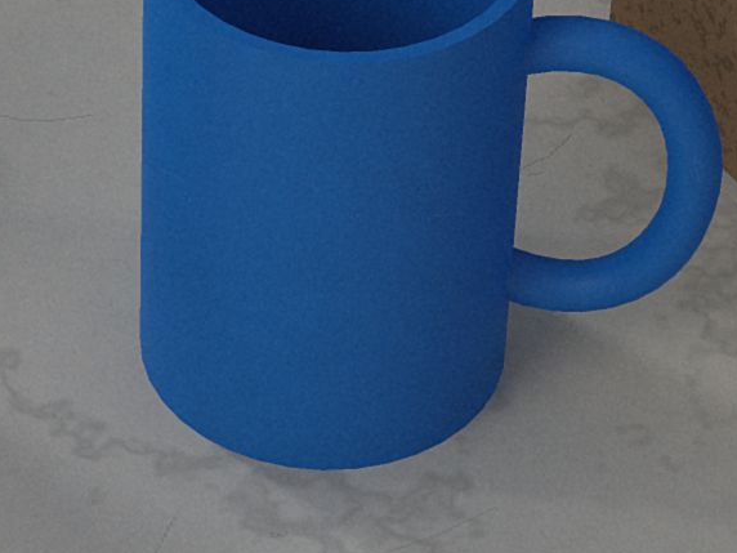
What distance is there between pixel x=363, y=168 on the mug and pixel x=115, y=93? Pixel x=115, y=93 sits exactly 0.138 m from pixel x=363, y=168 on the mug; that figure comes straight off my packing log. 0.138 m
